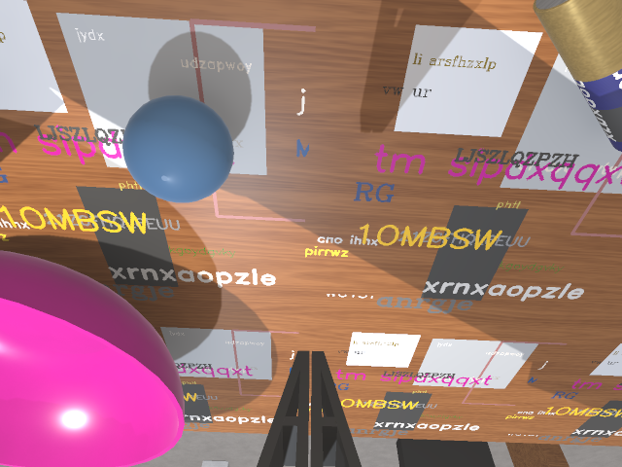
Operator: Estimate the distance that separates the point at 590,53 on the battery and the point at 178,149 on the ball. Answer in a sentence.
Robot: The point at 590,53 on the battery and the point at 178,149 on the ball are 137 mm apart.
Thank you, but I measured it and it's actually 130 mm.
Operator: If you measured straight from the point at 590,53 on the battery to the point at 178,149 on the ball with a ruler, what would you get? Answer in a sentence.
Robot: A straight line from the point at 590,53 on the battery to the point at 178,149 on the ball would be 130 mm long.
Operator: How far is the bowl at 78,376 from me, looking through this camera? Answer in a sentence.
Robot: The camera sees the bowl at 78,376 at a depth of 257 mm.
